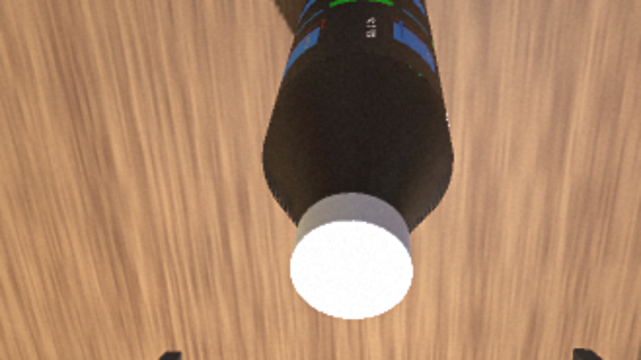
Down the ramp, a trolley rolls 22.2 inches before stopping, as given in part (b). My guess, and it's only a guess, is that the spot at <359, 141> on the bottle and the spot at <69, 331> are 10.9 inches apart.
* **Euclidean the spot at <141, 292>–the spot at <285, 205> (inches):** 9.4
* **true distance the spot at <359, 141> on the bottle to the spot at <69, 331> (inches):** 12.3
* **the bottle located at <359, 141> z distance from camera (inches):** 8
